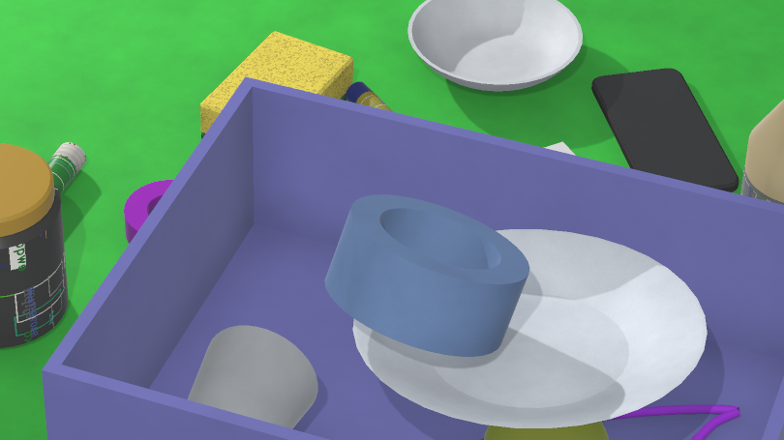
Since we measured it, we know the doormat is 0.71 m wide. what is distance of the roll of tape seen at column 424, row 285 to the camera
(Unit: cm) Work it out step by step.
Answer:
Actual size ≈ 10.9 cm
Edges: (338, 243), (514, 309)
Apparent size = √((514 − 338)² + (309 − 243)²) = 188 px
Focal length ≈ 2460 px
Distance from the camera = focal length × actual size / apparent size = 2460 × 10.9 / 188 = 142.6 cm
